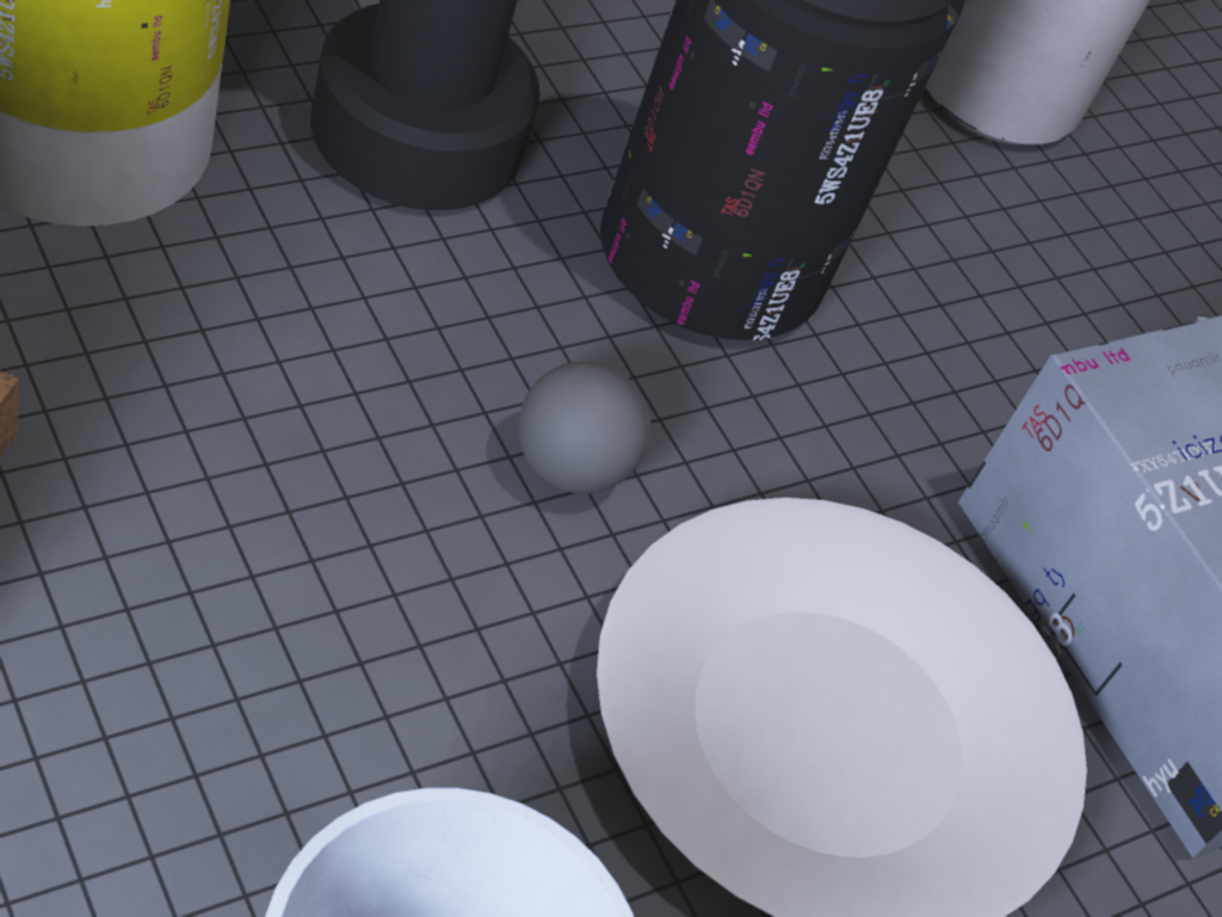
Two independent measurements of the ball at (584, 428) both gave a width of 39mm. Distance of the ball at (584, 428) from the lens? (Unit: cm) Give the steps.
Actual span = 3.9 cm, as given
Opposite edges: (518, 428), (649, 428)
Span in the image = 649 - 518 = 131 px
Focal length ≈ 1960 px
Depth = focal length * actual span / span in the image = 1960 * 3.9 / 131 = 58.4 cm
